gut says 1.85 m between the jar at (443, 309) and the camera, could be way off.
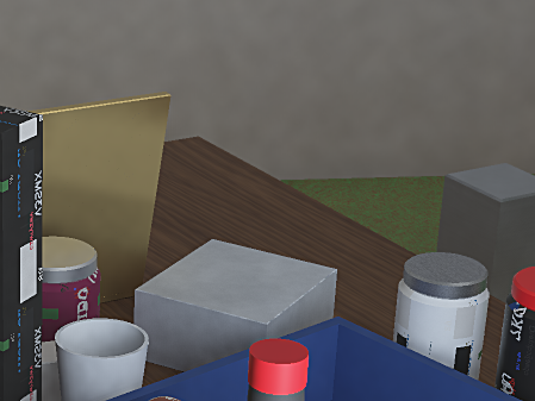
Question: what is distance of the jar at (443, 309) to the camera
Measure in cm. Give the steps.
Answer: Physical size ≈ 7.3 cm
Opposite edges: (396, 307), (485, 318)
Size in pixels = √((485 - 396)² + (318 - 307)²) = 90 px
Focal length ≈ 1710 px
Depth = focal length · physical size / size in pixels = 1710 · 7.3 / 90 = 138.7 cm
